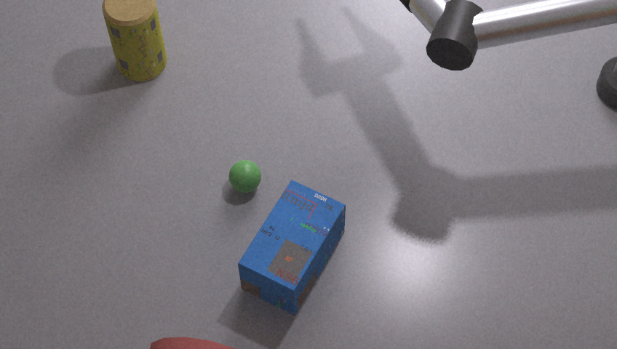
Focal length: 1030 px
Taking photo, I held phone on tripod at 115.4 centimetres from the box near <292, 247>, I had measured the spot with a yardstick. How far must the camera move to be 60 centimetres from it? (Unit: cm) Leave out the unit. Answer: 55.4
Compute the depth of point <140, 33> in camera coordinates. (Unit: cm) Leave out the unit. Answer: 127.3
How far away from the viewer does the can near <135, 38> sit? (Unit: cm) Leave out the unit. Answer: 127.8
